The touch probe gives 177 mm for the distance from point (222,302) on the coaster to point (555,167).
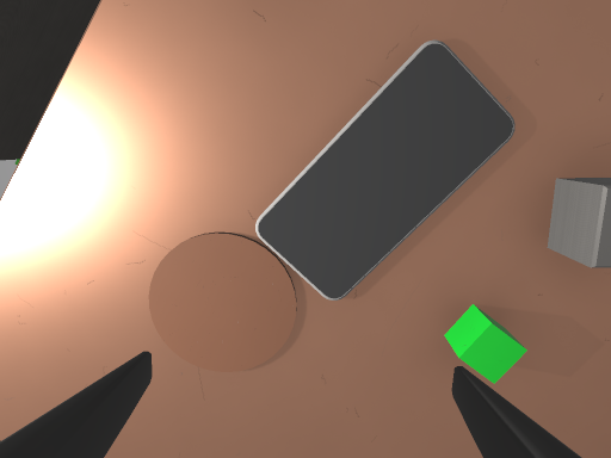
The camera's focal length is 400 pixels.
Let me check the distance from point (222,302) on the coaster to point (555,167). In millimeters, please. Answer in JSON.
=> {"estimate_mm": 177}
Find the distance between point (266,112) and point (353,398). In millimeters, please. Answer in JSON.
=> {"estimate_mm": 159}
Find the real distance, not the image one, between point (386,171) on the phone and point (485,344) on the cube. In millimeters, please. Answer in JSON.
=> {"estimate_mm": 94}
